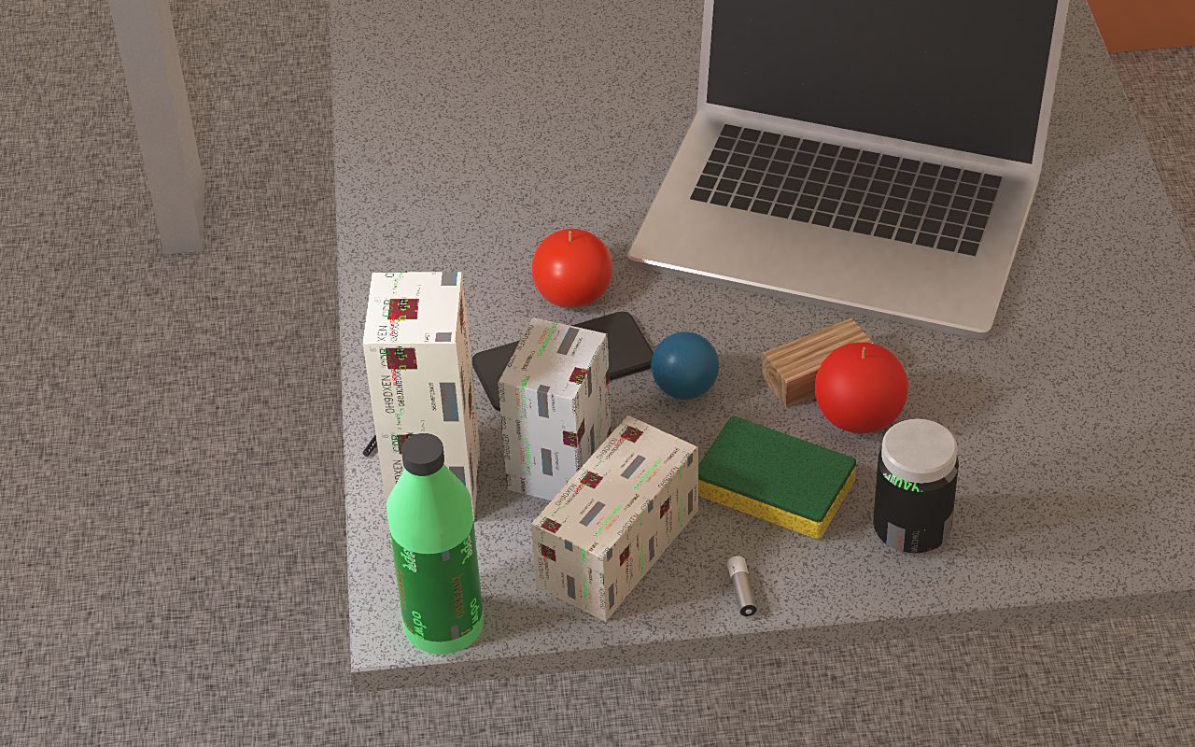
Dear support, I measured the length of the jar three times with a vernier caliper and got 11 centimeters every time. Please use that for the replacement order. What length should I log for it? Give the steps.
Real size = 11.0 cm (given)
So the length is 11.0 cm.
